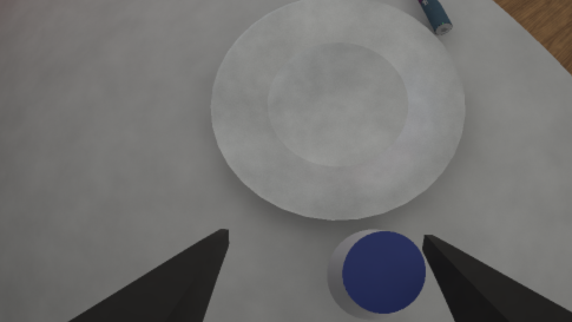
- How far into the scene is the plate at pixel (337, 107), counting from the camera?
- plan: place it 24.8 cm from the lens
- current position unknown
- About 29.1 cm.
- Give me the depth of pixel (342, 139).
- About 28.1 cm.
